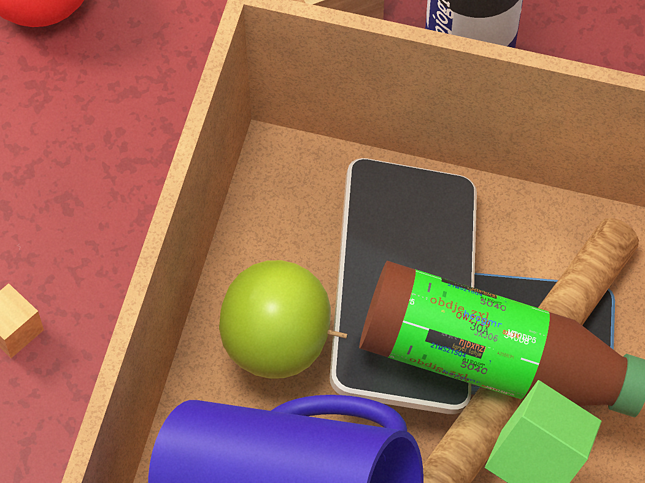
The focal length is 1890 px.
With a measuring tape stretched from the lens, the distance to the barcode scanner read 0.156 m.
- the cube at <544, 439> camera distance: 0.873 m
